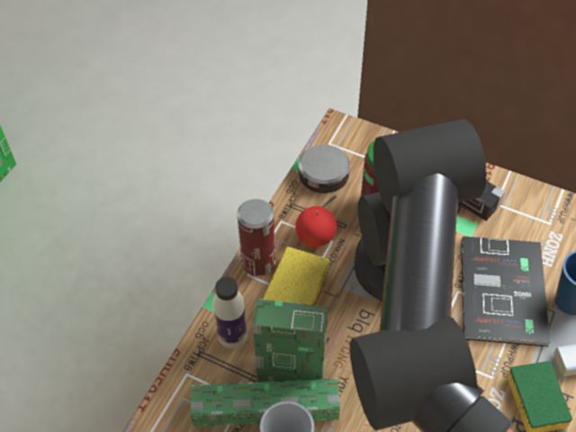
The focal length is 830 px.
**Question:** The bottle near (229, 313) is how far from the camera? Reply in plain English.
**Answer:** 44.6 in from the camera.

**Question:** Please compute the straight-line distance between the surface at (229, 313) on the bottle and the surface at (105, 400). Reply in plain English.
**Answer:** I'd say 35.2 in.

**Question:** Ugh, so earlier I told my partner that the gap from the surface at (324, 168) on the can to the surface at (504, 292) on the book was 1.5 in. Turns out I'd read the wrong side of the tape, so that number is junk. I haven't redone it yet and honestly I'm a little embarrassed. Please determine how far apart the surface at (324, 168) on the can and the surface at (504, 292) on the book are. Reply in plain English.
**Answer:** My estimate is 13.7 in.

